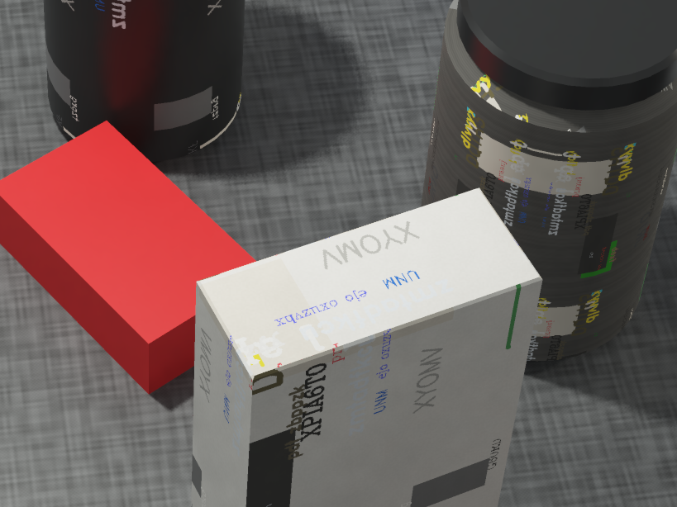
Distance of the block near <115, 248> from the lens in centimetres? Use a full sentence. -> Measured from the camera, the block near <115, 248> is 88.1 cm away.
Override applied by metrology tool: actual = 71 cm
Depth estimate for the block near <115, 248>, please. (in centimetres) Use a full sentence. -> The camera sees the block near <115, 248> at a depth of 71 cm.
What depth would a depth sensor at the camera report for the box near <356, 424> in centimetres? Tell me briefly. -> The depth at the box near <356, 424> is 56.7 cm.
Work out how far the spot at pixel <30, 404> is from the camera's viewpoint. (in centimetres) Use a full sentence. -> The spot at pixel <30, 404> has a depth from the camera of 70.1 cm.
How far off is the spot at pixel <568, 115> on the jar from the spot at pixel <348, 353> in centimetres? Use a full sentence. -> From the spot at pixel <568, 115> on the jar to the spot at pixel <348, 353> it is 12.9 cm.
